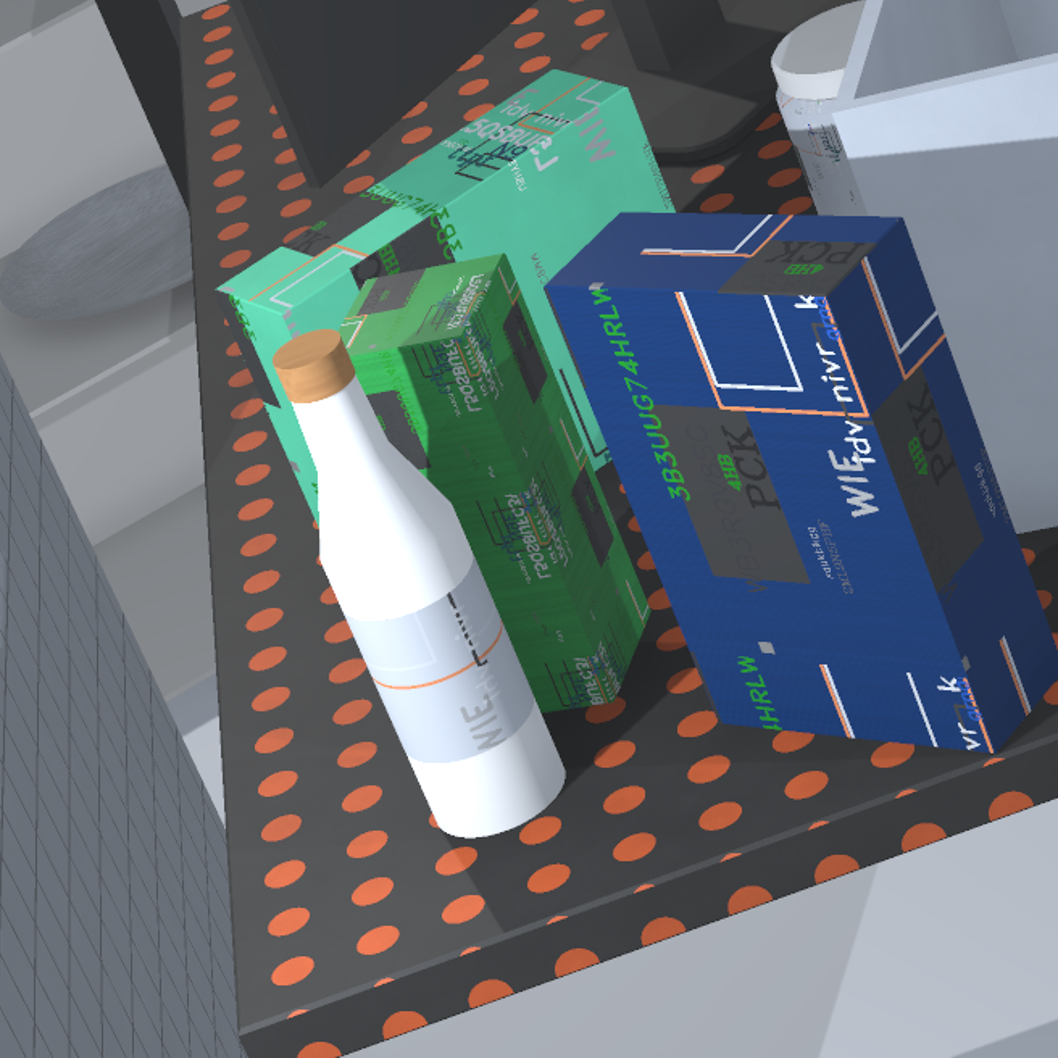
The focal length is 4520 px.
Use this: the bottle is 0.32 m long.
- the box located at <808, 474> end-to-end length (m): 0.32
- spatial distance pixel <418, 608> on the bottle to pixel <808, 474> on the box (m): 0.24
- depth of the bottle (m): 2.55
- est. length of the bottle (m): 0.32
